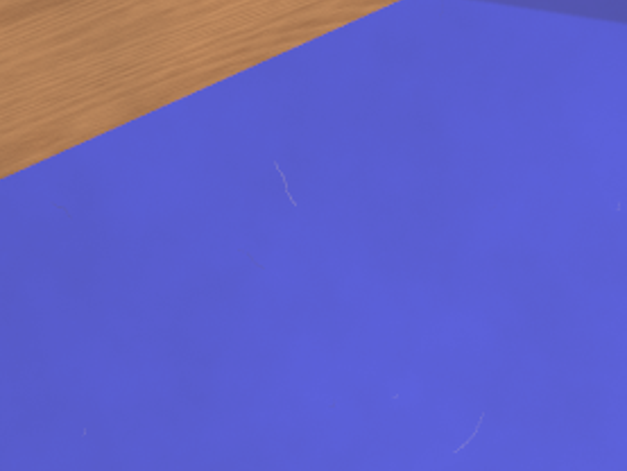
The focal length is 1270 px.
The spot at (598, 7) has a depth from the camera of 477 mm.
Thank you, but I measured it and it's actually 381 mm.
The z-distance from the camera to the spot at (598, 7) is 381 mm.
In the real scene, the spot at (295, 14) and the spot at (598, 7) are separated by 92 mm, point to point.
